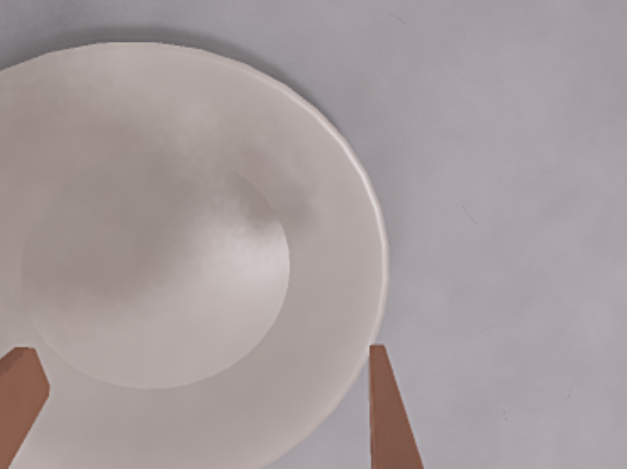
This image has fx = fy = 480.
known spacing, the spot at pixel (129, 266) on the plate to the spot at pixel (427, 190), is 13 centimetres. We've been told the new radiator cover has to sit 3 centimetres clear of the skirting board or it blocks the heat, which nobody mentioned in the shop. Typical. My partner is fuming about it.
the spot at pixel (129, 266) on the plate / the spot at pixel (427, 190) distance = 13 centimetres.
